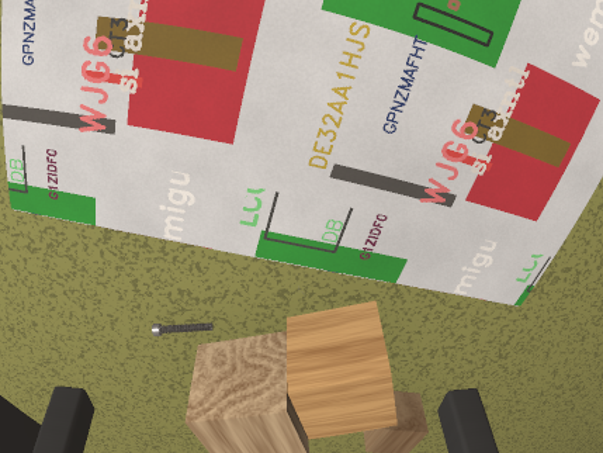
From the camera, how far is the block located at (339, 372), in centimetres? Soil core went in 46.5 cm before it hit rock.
17.2 cm
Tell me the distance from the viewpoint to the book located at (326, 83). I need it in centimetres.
11.4 cm
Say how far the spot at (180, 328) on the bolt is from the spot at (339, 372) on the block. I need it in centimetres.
7.9 cm
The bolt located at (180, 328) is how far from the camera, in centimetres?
20.1 cm
